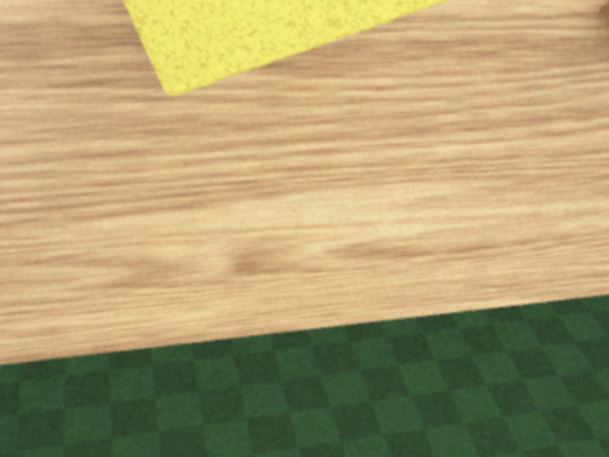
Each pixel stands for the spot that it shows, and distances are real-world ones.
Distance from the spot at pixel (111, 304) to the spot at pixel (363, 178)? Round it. 5 inches
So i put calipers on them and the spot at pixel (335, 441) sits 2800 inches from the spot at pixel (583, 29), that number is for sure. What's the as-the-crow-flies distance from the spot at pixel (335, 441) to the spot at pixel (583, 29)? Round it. That 2800 inches doesn't fit this picture. I'd estimate 21 inches.
